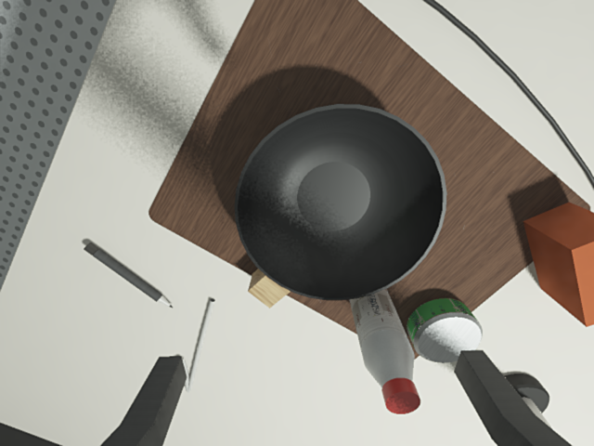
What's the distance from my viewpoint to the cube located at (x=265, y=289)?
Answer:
33.7 cm
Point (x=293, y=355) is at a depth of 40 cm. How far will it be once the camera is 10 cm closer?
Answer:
30 cm
